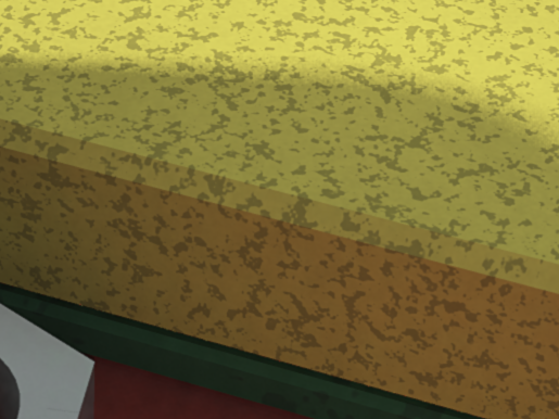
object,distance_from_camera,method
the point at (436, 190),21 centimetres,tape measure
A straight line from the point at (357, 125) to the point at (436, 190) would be 1 centimetre long.
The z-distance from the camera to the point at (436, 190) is 21 centimetres.
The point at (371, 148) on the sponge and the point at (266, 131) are 1 centimetre apart.
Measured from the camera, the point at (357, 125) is 22 centimetres away.
